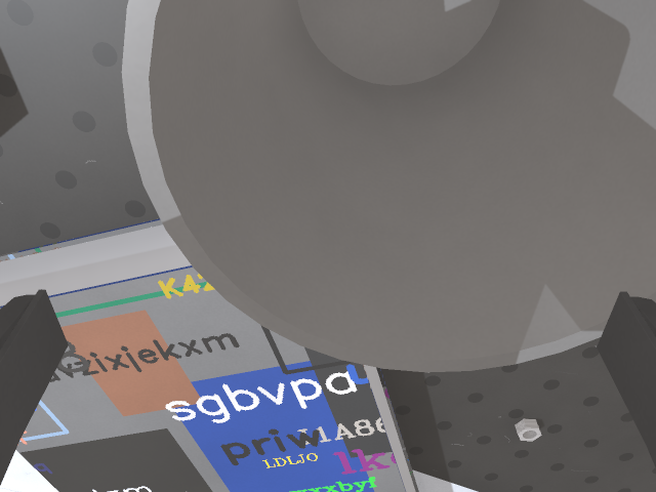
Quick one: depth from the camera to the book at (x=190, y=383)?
approximately 18.9 centimetres
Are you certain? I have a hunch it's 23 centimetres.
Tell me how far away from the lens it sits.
approximately 18.9 centimetres
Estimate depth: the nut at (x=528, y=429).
approximately 24.8 centimetres
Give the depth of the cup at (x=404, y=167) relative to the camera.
approximately 12.8 centimetres
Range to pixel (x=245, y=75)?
approximately 10.2 centimetres
